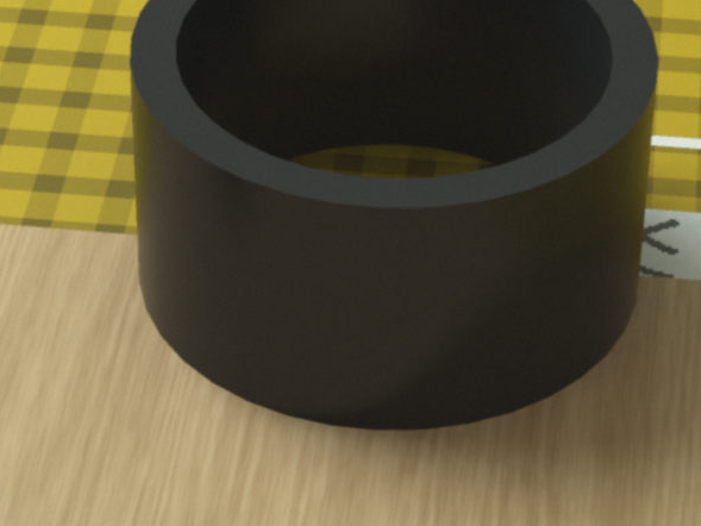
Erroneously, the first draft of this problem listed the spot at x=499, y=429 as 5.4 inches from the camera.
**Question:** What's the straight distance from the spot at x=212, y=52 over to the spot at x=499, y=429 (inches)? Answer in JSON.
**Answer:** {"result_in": 3.5}

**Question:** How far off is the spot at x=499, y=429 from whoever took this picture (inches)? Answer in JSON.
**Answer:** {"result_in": 20.6}

